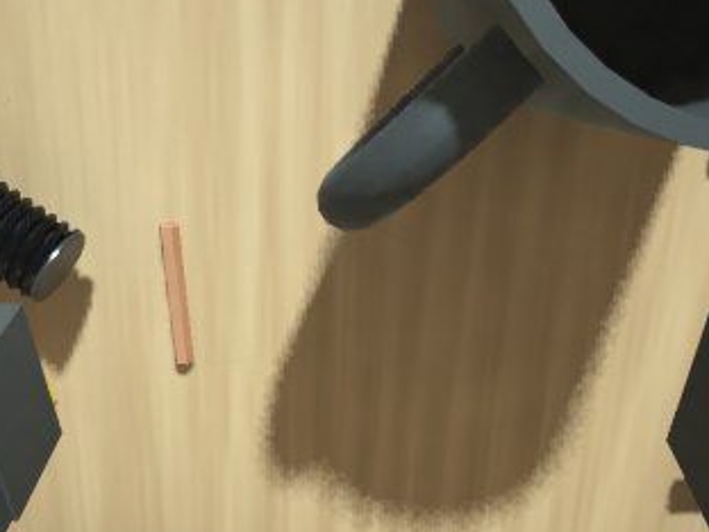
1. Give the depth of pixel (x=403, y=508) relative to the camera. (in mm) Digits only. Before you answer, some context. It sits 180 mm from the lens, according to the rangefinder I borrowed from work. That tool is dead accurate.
180
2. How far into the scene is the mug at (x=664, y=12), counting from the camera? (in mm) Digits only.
144
